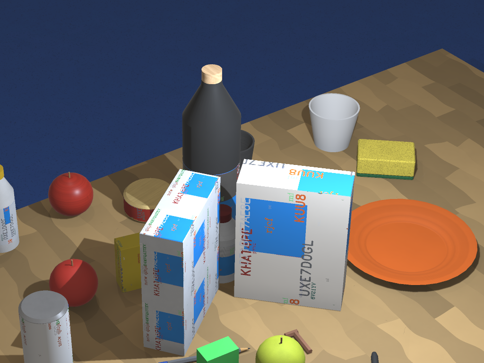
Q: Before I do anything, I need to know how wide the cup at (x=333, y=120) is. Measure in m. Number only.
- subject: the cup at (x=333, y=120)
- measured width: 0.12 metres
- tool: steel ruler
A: 0.12
